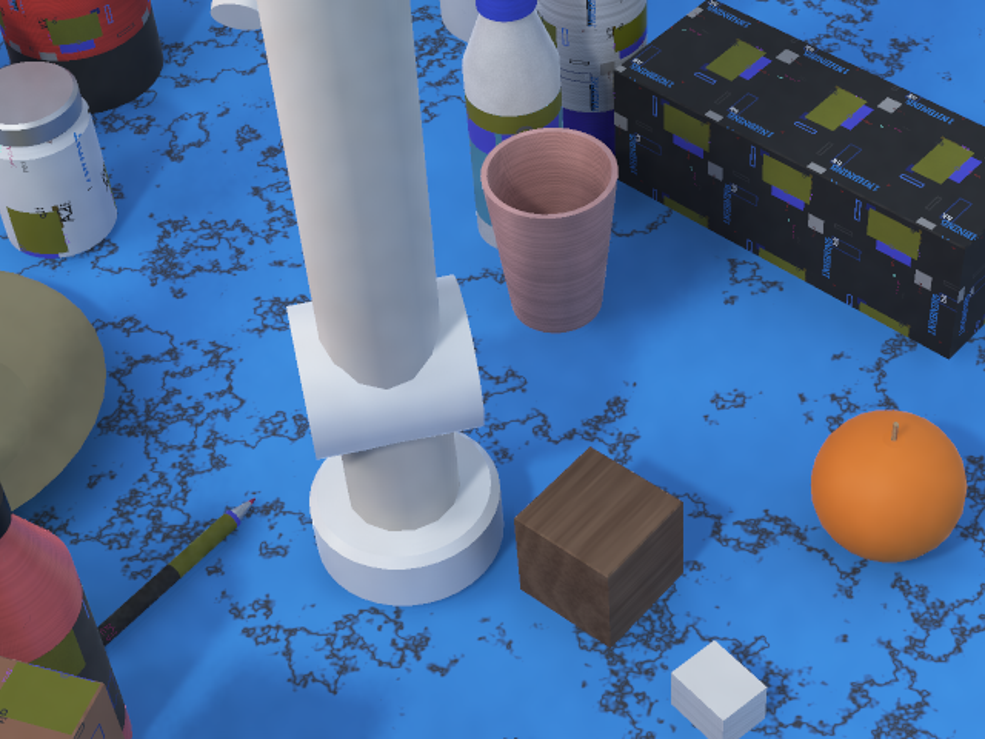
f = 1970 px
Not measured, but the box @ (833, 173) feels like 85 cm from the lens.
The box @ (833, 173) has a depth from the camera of 97 cm.
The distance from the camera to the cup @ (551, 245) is 96 cm.
